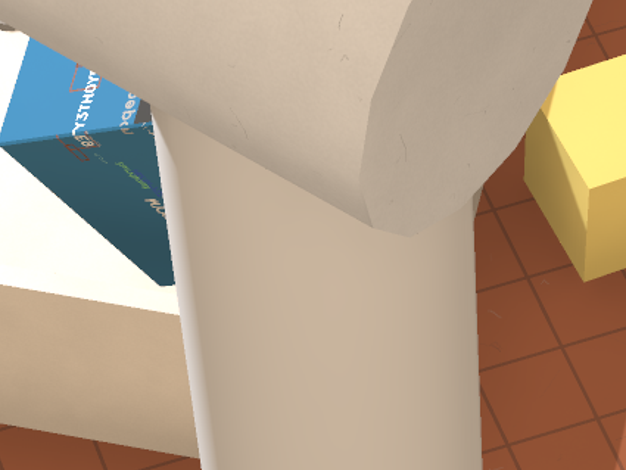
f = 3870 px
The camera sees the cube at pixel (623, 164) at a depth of 1278 millimetres.
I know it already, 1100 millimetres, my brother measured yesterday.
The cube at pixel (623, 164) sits 1100 millimetres from the camera.
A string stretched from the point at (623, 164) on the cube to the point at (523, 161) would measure 62 millimetres.
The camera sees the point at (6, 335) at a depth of 1065 millimetres.
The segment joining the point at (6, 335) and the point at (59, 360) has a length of 16 millimetres.
